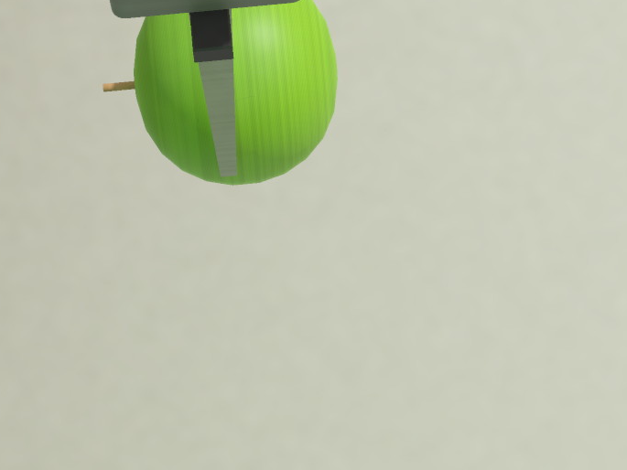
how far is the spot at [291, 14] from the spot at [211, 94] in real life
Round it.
0.06 metres
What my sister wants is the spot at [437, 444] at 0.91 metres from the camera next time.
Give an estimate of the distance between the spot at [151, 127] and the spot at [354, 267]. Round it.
0.93 metres
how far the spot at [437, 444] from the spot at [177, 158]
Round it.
0.9 metres
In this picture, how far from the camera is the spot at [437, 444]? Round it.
1.41 metres
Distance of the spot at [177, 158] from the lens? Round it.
0.55 metres
